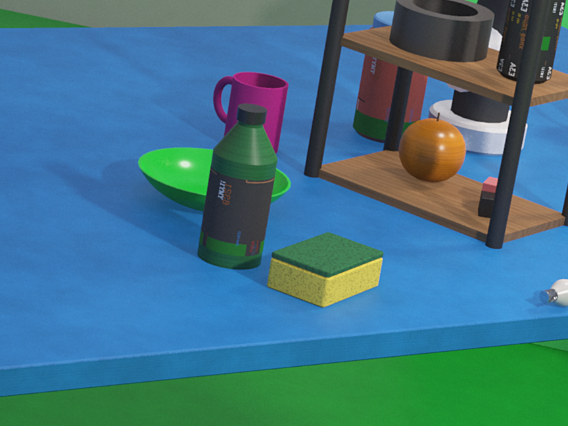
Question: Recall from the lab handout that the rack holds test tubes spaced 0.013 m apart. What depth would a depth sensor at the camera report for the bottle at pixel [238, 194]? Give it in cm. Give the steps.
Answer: Actual span ≈ 6.6 cm
Endpoints: (208, 181), (272, 191)
Span in pixels = sqrt((272 - 208)^2 + (191 - 181)^2) = 65 px
Focal length ≈ 2550 px
Depth = focal length * actual span / span in pixels = 2550 * 6.6 / 65 = 258.9 cm
